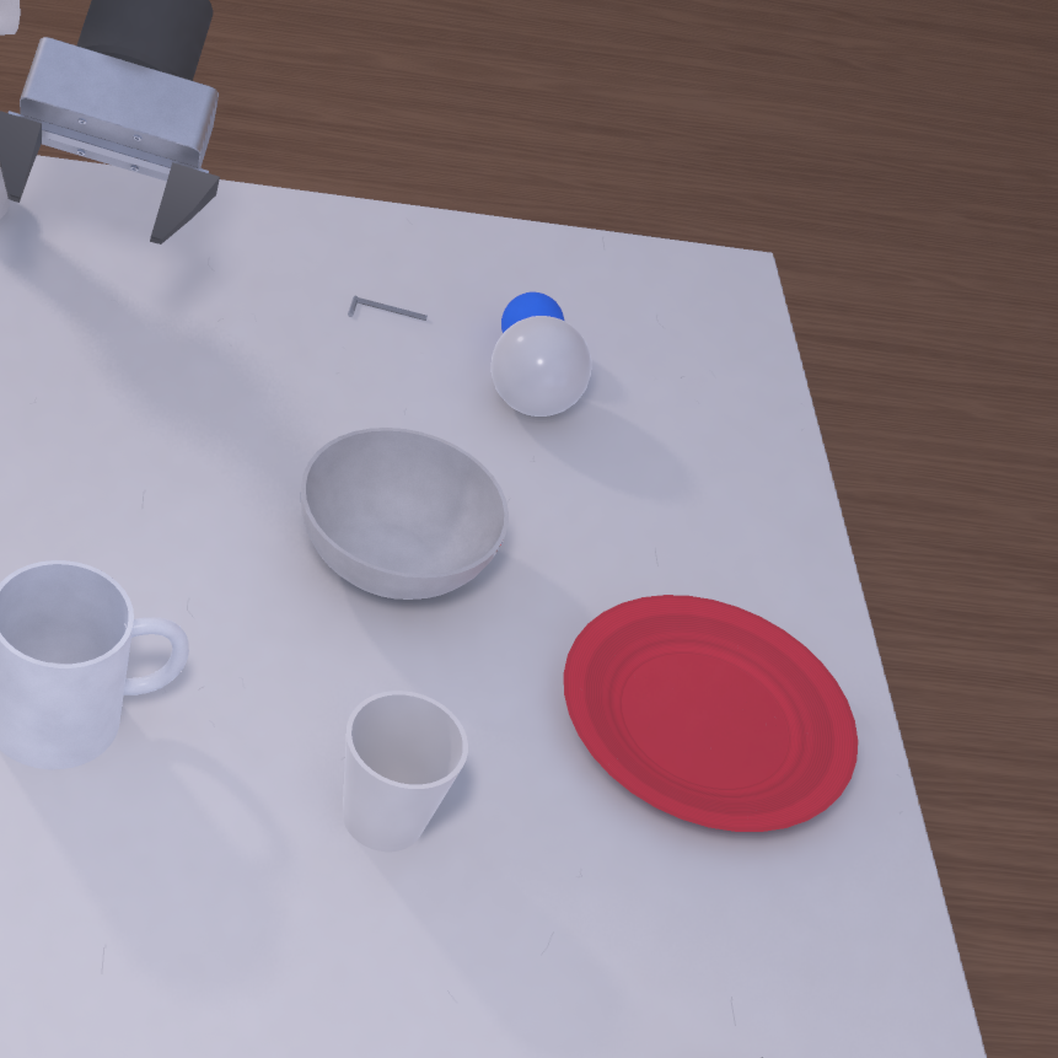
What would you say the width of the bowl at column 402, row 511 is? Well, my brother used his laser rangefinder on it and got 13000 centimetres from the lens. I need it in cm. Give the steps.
13000 centimetres can't be right, so I'll go by the picture.
Depth ≈ 127.3 cm
Edges: (302, 513), (508, 513)
Apparent span = 508 − 302 = 206 px
Focal length ≈ 1950 px
Actual span = depth × apparent span ÷ focal length = 127.3 × 206 ÷ 1950 = 13.4 cm
